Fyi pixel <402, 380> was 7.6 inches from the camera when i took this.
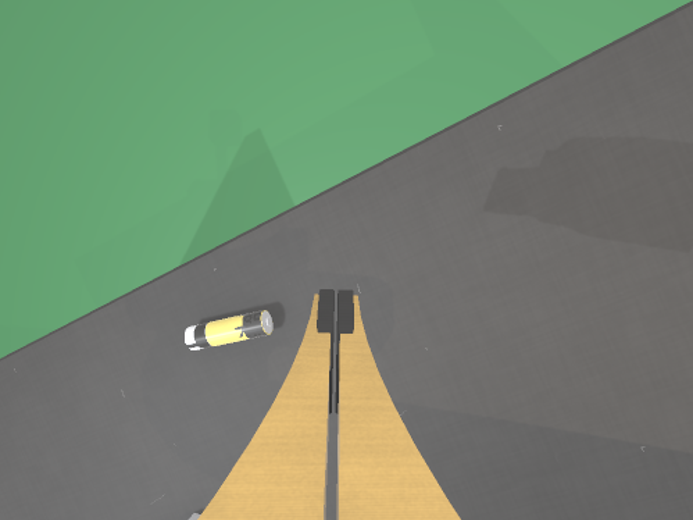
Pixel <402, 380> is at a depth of 7.6 inches.
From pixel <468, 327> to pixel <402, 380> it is 1.5 inches.
